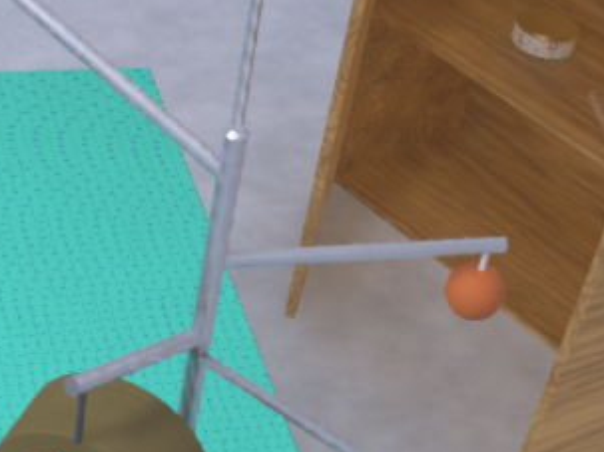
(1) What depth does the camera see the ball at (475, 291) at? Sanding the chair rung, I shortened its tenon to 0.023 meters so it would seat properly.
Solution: Roughly 0.771 meters from the viewpoint.
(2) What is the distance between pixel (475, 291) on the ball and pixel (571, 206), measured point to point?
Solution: 1.605 meters
